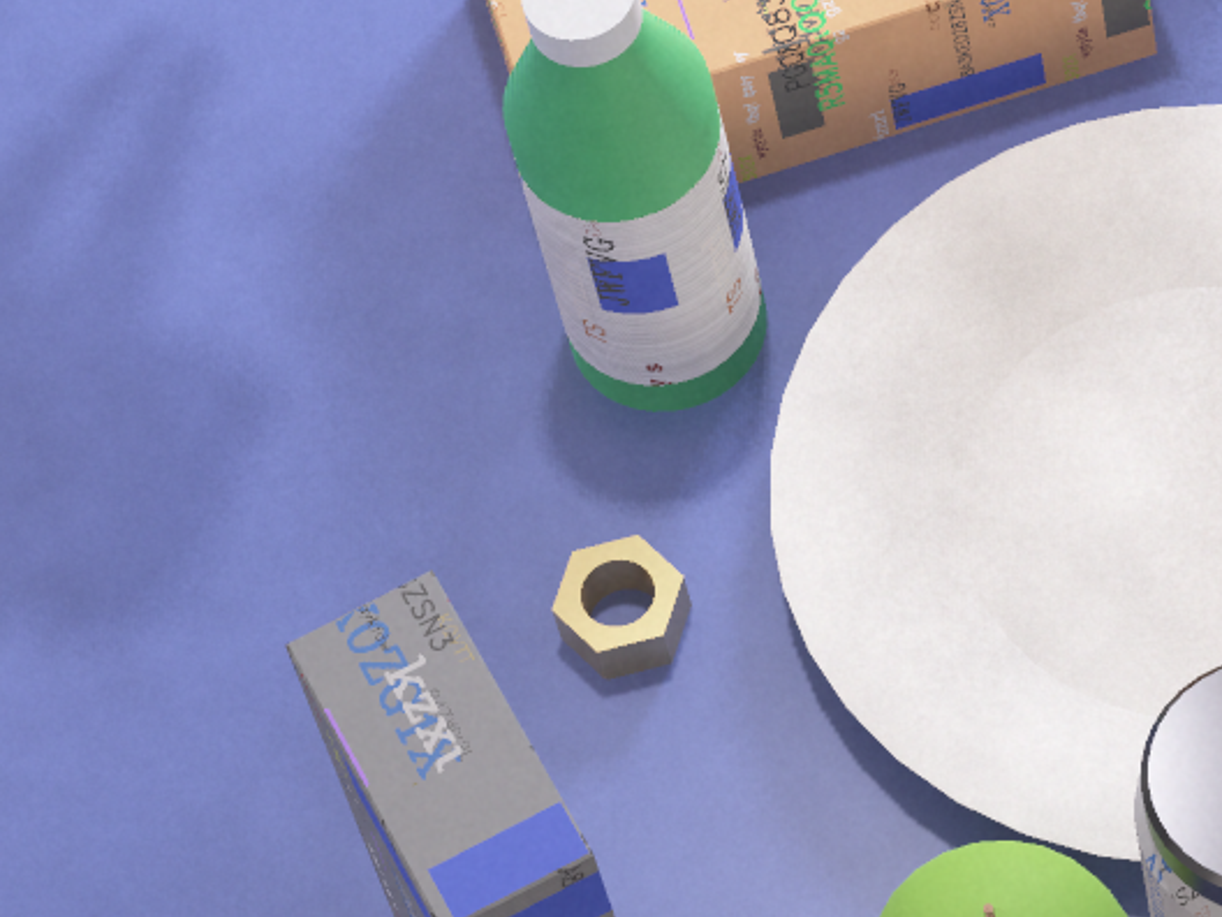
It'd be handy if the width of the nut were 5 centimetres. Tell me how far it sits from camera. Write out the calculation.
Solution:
Real size ~ 3.6 cm
Edge pixels: (555, 625), (685, 590)
Size in the image = sqrt((685 - 555)**2 + (625 - 590)**2) = 135 px
Focal length ~ 6150 px
Distance = focal length * real size / size in the image = 6150 * 3.6 / 135 = 164.0 cm
